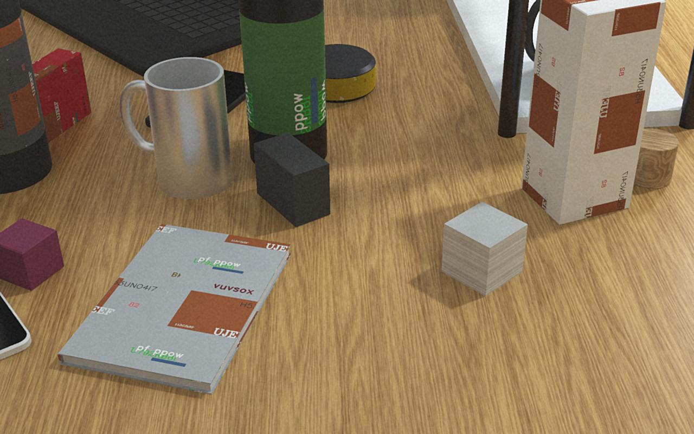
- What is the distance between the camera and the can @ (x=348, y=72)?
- ~1023 millimetres
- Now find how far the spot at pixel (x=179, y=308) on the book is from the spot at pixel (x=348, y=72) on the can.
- ~388 millimetres
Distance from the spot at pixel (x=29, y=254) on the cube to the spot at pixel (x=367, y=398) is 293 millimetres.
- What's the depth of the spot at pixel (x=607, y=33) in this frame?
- ~750 millimetres
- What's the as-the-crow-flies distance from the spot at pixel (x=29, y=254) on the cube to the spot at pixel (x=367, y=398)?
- 293 millimetres
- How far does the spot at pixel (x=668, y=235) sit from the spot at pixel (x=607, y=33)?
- ~189 millimetres
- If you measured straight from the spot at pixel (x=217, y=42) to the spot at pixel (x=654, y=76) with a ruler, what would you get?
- ~500 millimetres
